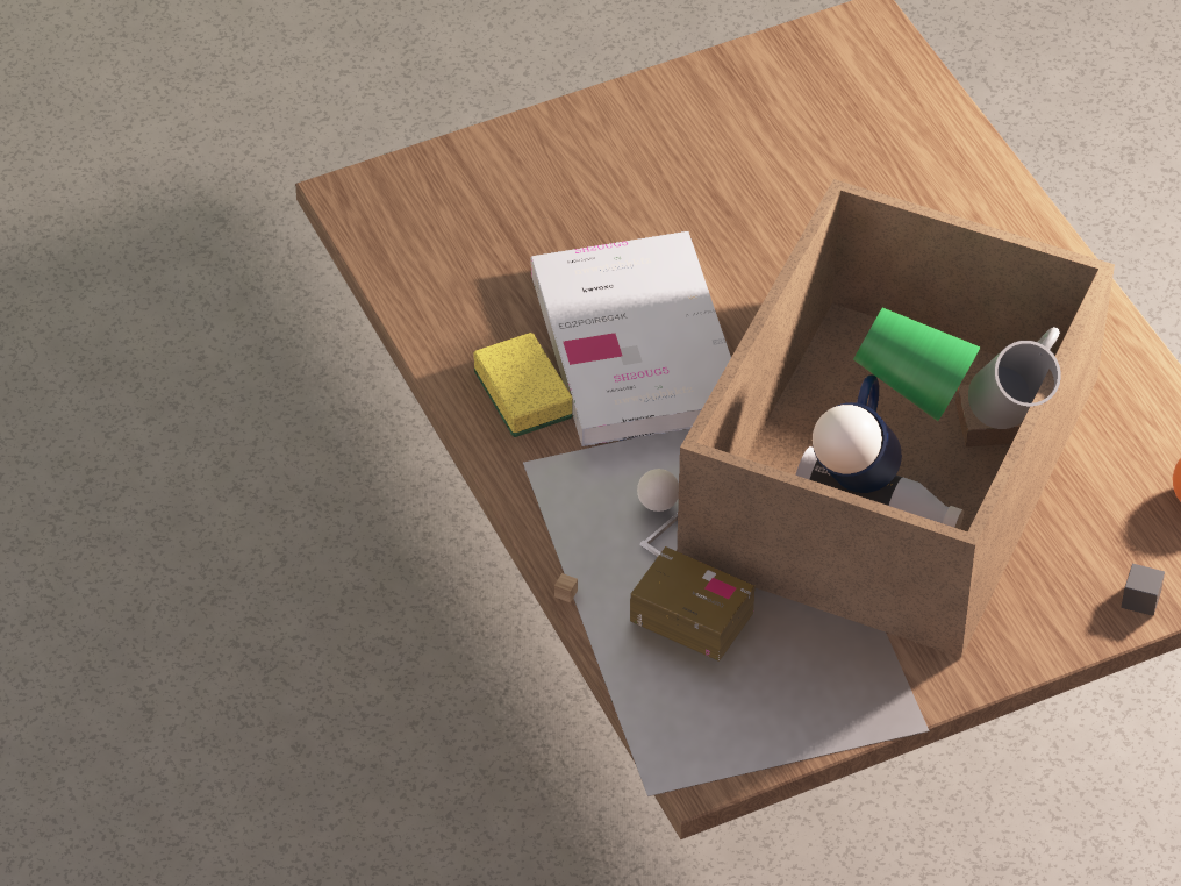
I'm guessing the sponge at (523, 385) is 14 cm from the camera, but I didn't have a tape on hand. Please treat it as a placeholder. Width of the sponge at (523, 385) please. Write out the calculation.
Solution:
Depth ~ 391.6 cm
Endpoints: (493, 402), (552, 367)
Size in pixels = sqrt((552 - 493)**2 + (402 - 367)**2) = 69 px
Focal length ~ 3820 px
Actual size = depth * size in pixels / focal length = 391.6 * 69 / 3820 = 7.1 cm
